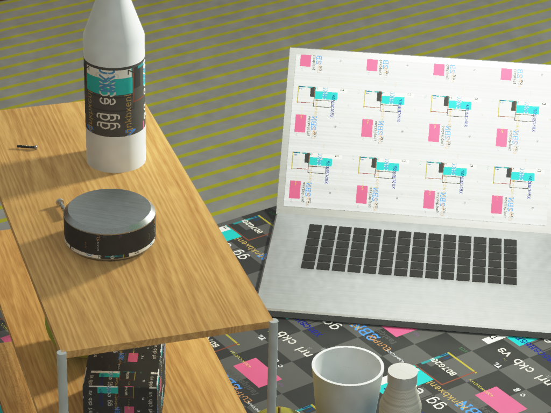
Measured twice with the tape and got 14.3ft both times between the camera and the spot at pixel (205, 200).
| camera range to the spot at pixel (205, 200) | 14.3ft |
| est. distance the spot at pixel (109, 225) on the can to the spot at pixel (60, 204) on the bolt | 0.4ft |
